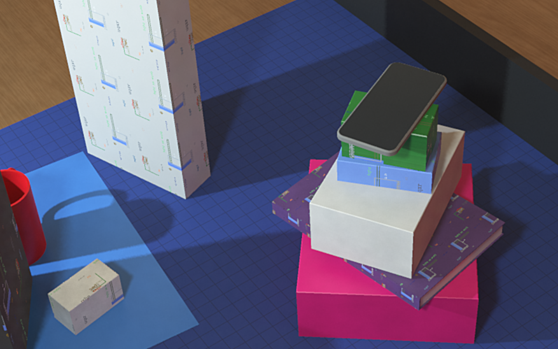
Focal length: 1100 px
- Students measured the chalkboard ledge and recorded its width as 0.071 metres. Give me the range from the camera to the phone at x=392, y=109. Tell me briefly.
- Estimated at 1.2 metres.
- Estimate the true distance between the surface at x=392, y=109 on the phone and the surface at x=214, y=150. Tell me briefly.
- 0.4 metres or so.
